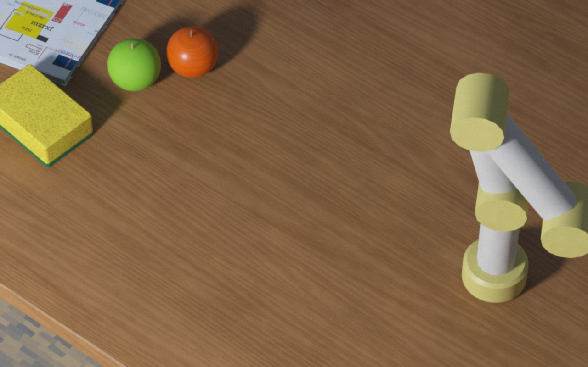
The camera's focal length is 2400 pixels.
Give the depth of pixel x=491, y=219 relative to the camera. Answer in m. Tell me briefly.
Close to 2.57 m.
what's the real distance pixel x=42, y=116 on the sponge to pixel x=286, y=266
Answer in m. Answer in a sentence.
The distance is about 0.34 m.
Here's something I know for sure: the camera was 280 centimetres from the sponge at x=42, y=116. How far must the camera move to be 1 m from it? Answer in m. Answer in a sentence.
Going by the figure you gave, it's 1.8 m.
